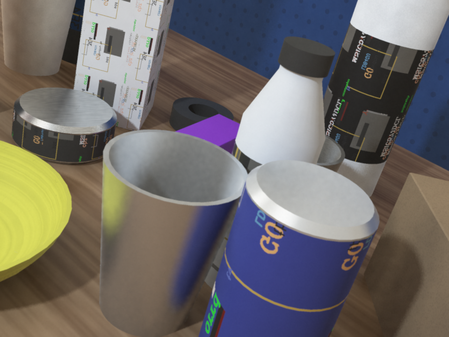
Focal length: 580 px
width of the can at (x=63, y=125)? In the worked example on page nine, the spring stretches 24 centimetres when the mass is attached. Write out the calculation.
Depth ≈ 48.0 cm
Edges: (13, 117), (113, 134)
Size in the image = √((113 − 13)² + (134 − 117)²) = 101 px
Real size = depth × size in the image ÷ focal length = 48.0 × 101 ÷ 580 = 8.4 cm
